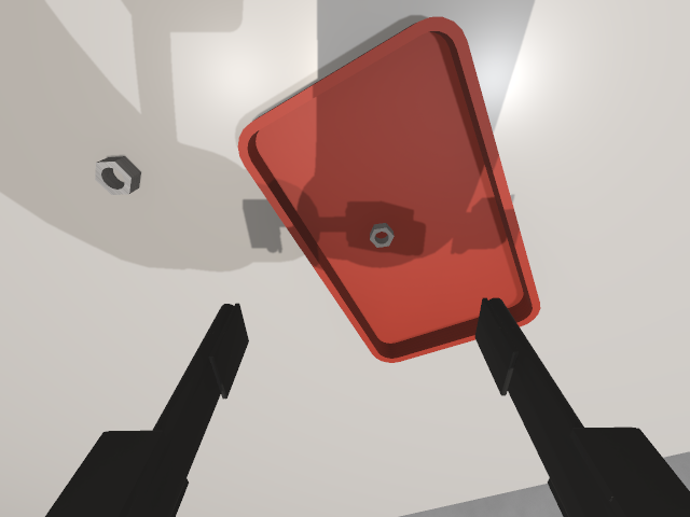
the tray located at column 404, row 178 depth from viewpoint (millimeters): 187
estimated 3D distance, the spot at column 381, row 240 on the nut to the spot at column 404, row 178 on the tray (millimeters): 41
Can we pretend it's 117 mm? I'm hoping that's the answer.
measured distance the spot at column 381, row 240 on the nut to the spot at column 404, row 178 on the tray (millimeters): 41
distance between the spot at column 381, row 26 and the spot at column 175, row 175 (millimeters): 138
